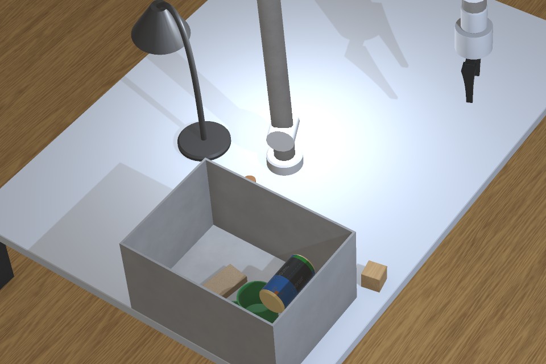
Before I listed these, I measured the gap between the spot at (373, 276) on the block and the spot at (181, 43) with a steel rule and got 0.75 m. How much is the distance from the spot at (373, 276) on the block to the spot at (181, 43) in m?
0.75 m
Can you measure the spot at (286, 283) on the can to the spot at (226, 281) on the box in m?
about 0.23 m
